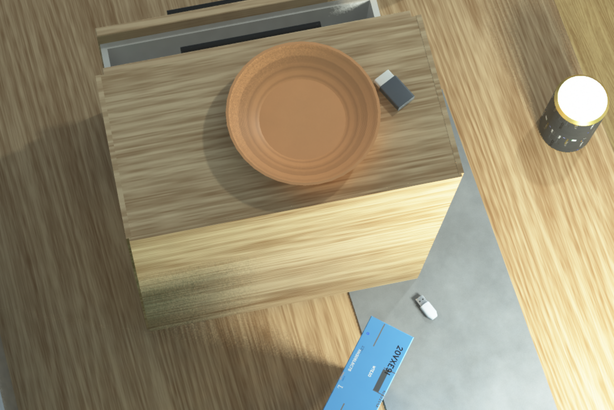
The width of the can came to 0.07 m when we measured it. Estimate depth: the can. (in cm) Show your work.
Real size = 7.0 cm (from the question)
Edge pixels: (550, 98), (597, 128)
Size in pixels = sqrt((597 - 550)^2 + (128 - 98)^2) = 56 px
Focal length: about 1470 px
Depth = focal length * real size / size in pixels = 1470 * 7.0 / 56 = 183.8 cm
